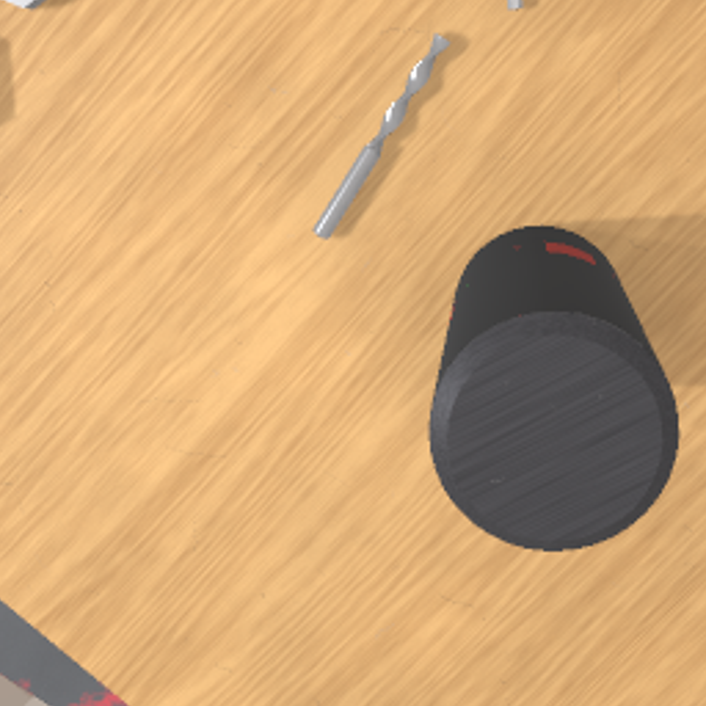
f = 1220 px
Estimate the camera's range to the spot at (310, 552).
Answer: 16.1 in
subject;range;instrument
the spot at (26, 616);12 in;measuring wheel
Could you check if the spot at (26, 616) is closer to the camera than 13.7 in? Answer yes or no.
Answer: yes
